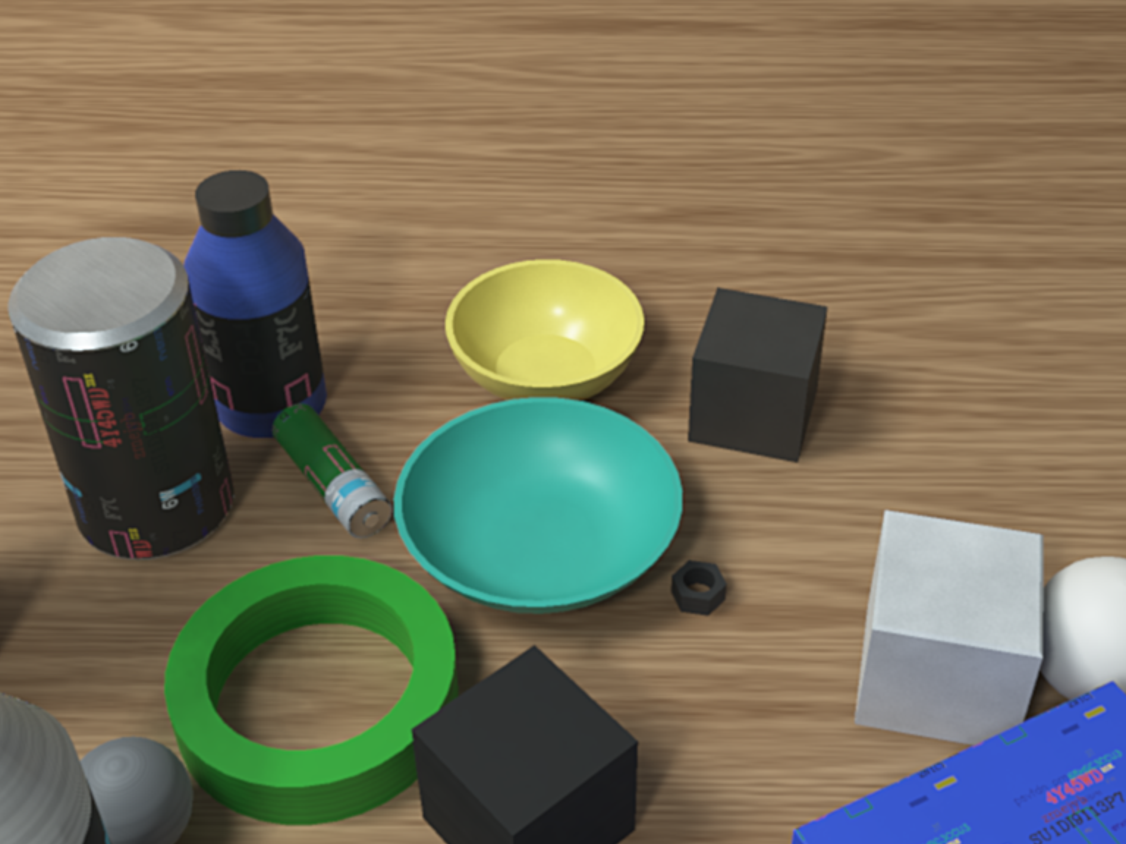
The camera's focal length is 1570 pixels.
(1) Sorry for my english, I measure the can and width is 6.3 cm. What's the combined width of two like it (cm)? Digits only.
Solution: 12.6
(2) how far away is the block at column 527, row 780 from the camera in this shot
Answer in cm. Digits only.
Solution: 50.3
